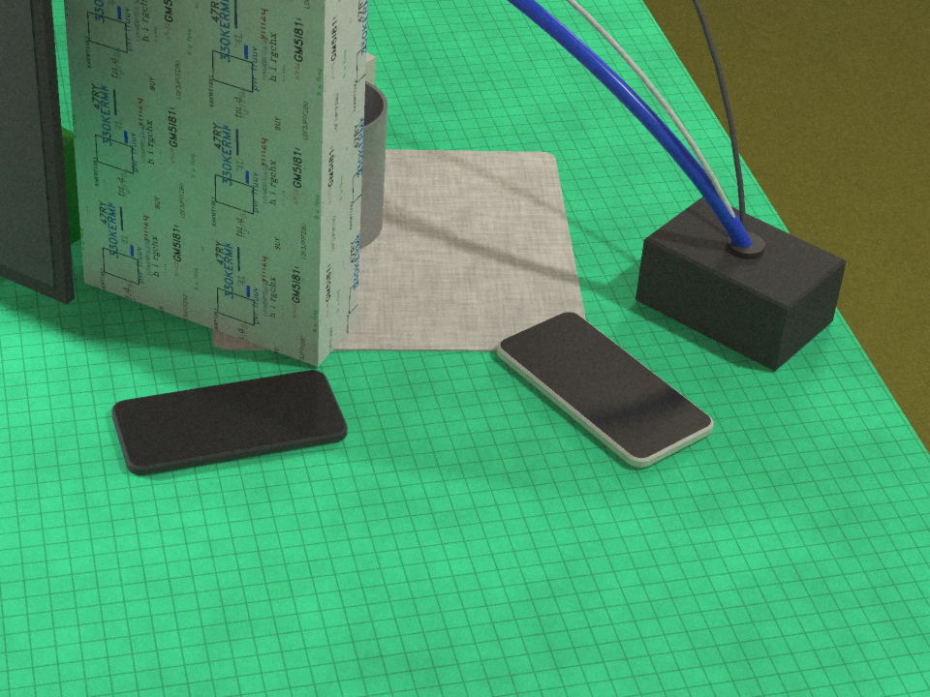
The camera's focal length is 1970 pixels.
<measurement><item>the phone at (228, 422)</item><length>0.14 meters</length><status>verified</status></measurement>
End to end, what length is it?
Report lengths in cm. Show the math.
Physical span ≈ 14.0 cm (from the question)
No estimate is needed, so the answer is 14.0 cm.
